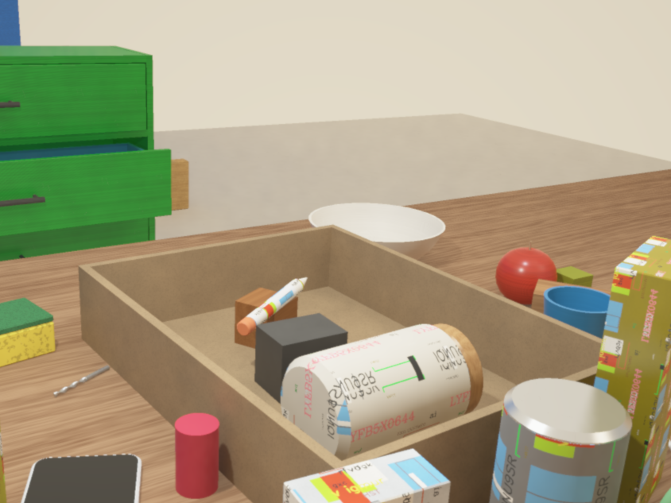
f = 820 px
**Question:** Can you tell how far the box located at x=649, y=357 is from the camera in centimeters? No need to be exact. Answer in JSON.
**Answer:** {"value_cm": 51}

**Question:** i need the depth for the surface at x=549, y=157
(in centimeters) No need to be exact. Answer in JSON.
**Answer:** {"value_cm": 528}

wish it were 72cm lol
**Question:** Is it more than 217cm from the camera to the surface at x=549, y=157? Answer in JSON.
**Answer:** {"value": true}

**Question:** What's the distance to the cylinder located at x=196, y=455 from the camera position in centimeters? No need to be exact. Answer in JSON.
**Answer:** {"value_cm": 55}

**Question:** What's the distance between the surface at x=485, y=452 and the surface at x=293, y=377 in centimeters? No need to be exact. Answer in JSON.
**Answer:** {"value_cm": 14}

